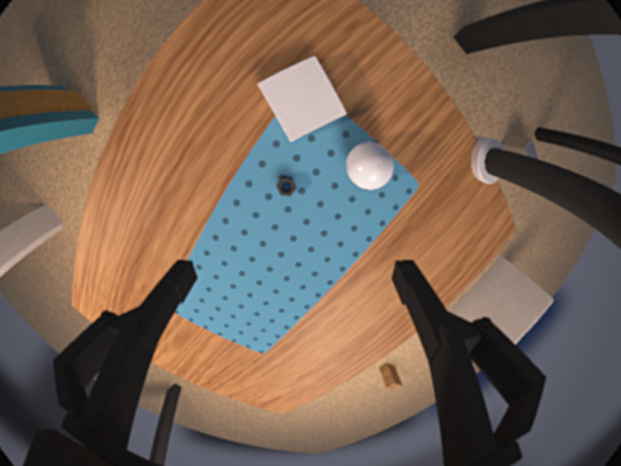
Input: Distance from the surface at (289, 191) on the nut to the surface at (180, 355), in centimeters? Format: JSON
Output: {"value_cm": 51.5}
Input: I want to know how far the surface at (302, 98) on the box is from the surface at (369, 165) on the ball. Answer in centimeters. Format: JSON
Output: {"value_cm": 12.3}
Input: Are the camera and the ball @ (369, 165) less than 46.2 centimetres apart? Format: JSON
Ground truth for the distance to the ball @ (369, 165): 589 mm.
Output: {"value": false}
